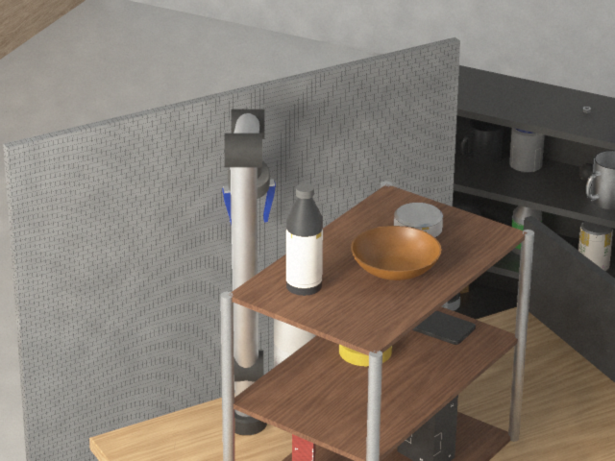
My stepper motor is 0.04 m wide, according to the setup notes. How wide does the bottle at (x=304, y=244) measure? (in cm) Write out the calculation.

Depth ≈ 344.9 cm
Endpoints: (286, 239), (322, 239)
Size in the image = 322 − 286 = 36 px
Focal length ≈ 2090 px
Physical size = depth × size in the image ÷ focal length = 344.9 × 36 ÷ 2090 = 5.9 cm
